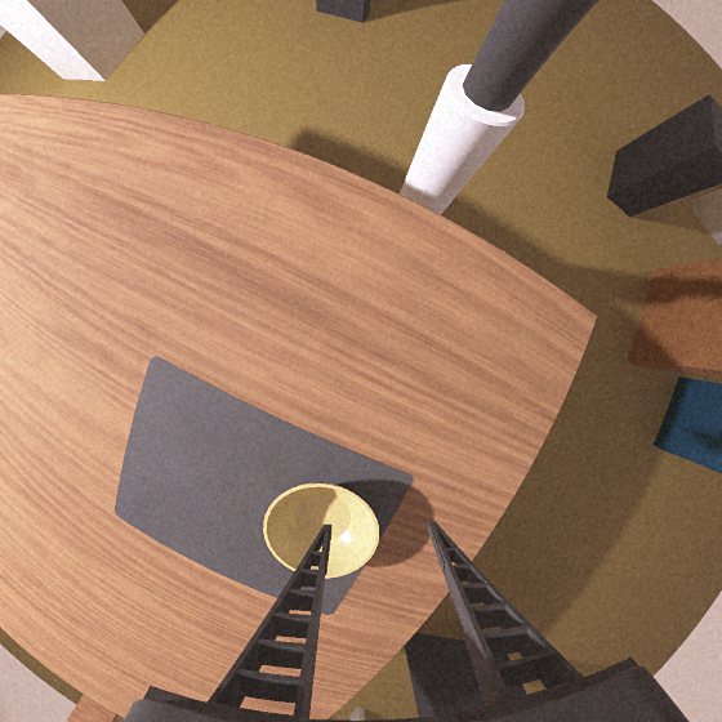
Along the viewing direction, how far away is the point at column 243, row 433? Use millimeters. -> It's roughly 306 mm from the lens.
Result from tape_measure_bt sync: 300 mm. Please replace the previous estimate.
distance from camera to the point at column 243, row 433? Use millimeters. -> 300 mm from the camera.
